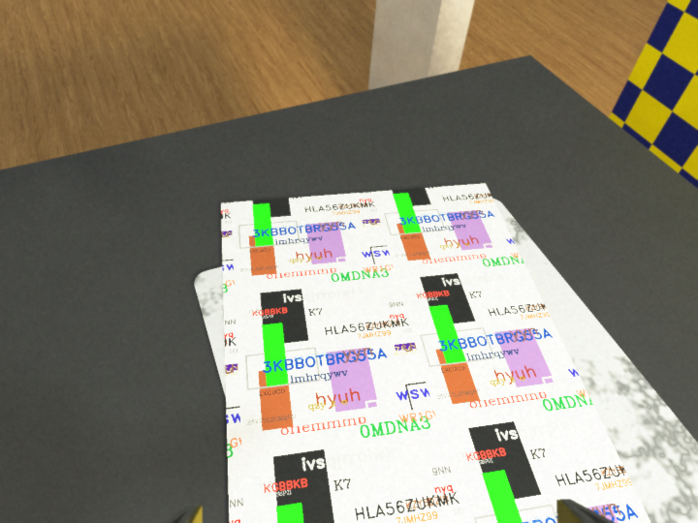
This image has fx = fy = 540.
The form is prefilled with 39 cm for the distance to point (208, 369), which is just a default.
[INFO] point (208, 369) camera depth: 31.6 cm
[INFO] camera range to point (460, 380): 31.8 cm
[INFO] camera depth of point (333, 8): 245.2 cm
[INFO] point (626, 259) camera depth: 39.2 cm
